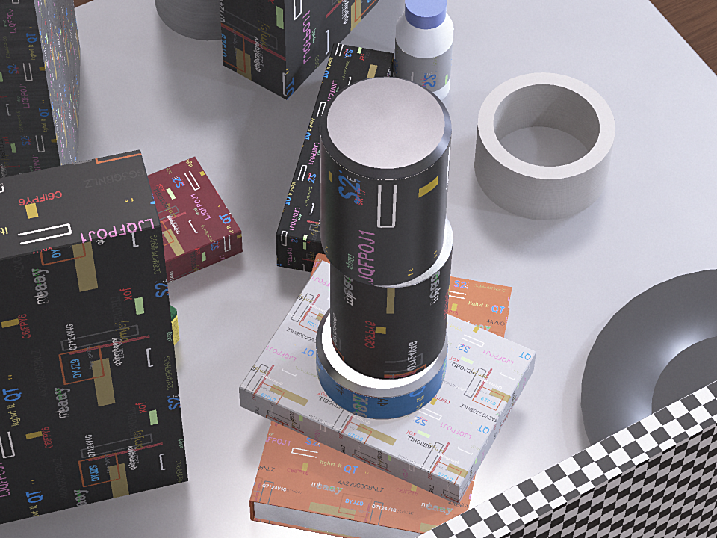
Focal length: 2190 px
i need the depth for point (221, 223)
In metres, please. 1.53 m
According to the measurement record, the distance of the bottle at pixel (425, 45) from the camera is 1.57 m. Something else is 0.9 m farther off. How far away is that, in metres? 2.47 m
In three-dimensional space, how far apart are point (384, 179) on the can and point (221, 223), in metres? 0.34 m
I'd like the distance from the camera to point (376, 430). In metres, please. 1.4 m
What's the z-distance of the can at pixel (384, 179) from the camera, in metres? 1.2 m
